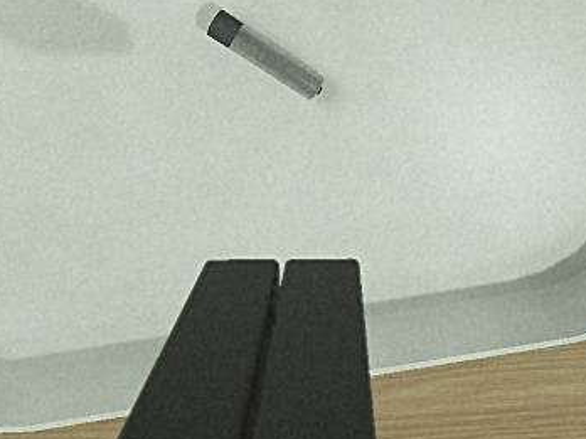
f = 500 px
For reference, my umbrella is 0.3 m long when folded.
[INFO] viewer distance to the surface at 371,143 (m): 0.195
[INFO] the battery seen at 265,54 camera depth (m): 0.171
